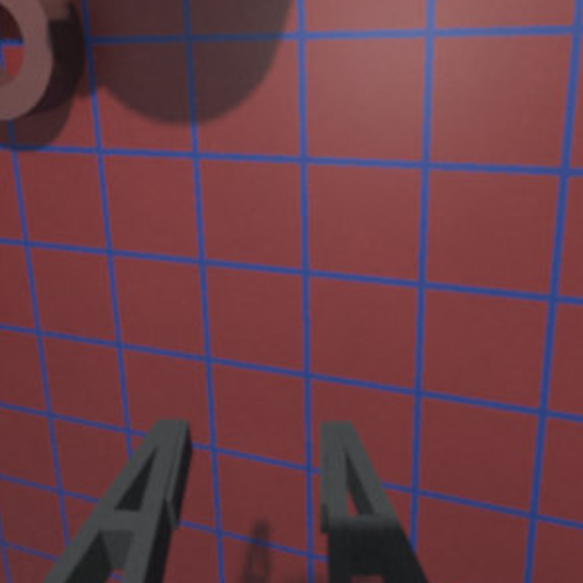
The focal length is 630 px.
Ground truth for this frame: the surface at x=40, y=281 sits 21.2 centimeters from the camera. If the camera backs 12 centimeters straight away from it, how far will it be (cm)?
33.2
